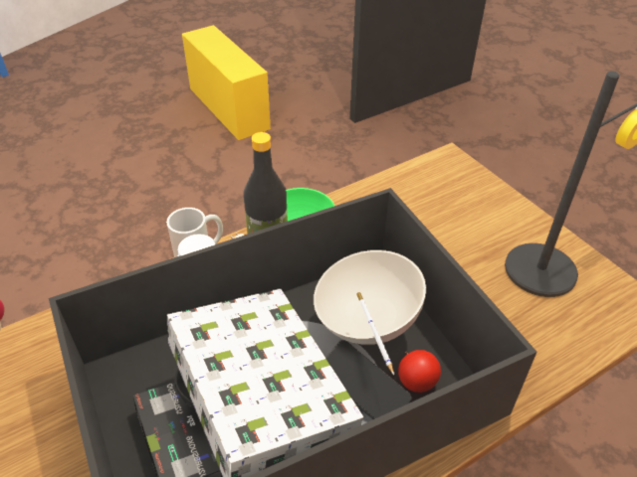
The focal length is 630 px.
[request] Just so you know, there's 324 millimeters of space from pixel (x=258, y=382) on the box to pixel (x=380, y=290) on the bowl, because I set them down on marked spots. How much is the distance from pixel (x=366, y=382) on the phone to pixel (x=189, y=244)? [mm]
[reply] 386
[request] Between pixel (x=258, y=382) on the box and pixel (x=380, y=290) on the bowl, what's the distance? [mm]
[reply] 324
